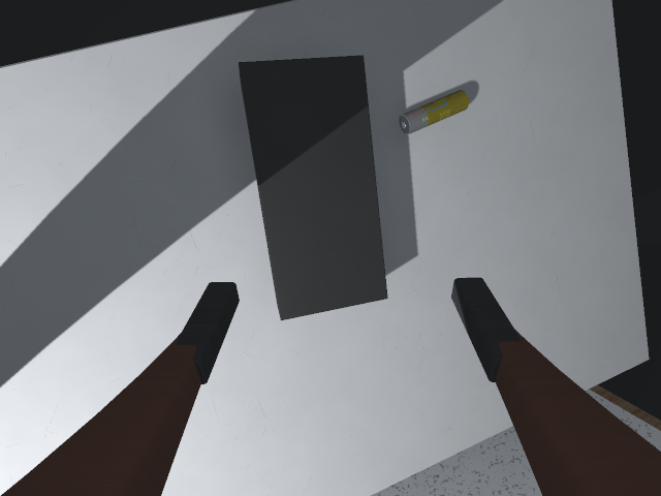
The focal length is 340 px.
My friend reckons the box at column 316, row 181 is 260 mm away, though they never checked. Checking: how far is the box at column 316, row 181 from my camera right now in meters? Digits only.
0.3
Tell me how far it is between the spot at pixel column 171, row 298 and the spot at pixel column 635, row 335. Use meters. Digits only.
0.606
